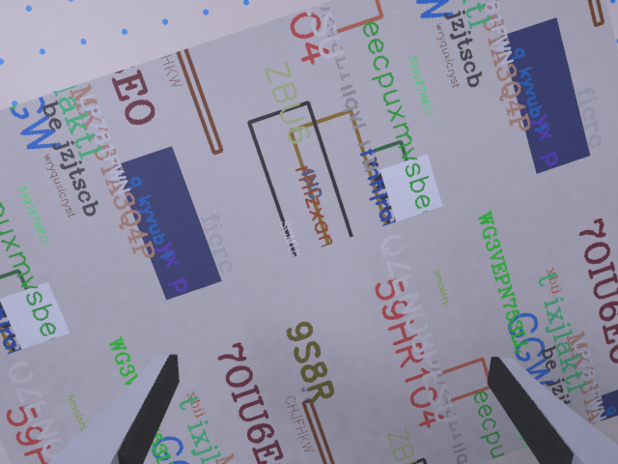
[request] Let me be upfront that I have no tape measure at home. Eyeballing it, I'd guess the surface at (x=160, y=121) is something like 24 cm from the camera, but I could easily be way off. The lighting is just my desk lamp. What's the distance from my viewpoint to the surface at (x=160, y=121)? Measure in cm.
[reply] 17.1
